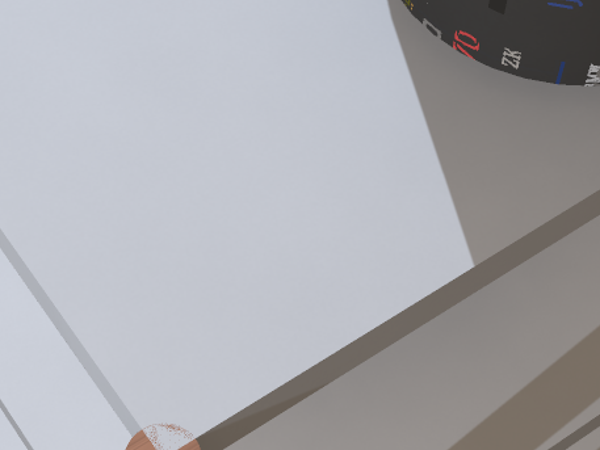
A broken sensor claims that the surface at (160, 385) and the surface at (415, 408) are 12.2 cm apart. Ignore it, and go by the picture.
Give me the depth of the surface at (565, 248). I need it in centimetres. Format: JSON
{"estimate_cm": 43.2}

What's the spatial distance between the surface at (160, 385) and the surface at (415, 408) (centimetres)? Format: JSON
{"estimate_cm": 16.3}

